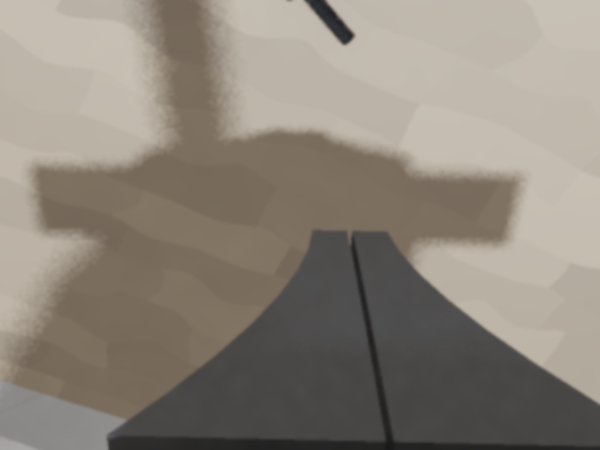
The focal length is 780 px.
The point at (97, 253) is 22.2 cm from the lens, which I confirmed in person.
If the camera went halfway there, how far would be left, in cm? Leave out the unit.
11.1
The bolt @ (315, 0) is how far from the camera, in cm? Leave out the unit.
17.2
